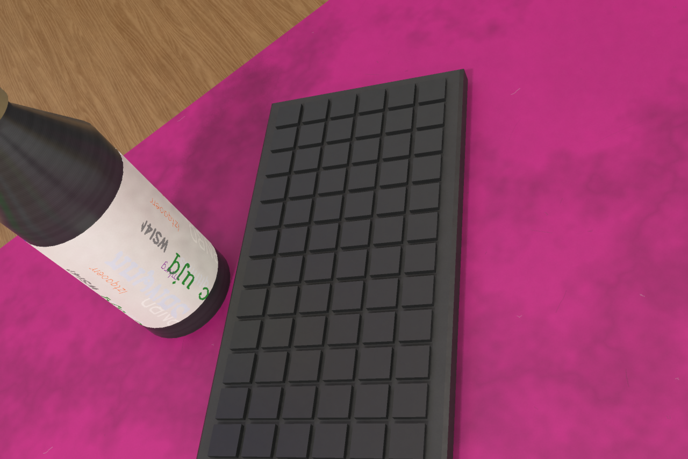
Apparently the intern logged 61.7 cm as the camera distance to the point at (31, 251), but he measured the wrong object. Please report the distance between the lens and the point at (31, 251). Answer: 53.2 cm
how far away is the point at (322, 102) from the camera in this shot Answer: 47.6 cm
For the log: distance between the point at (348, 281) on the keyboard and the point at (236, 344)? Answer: 6.8 cm
